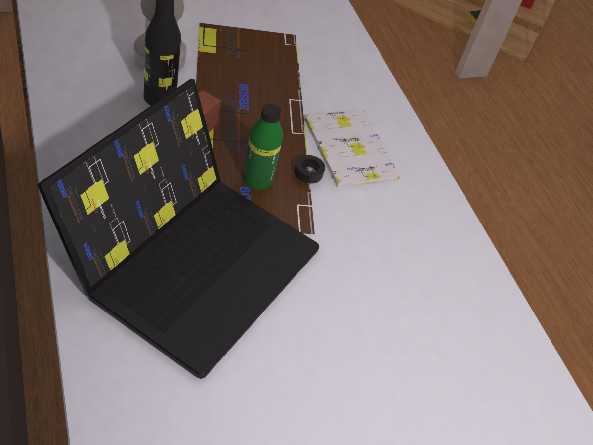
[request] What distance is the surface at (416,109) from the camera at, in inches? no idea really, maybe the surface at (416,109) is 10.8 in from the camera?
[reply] approx. 100.5 in
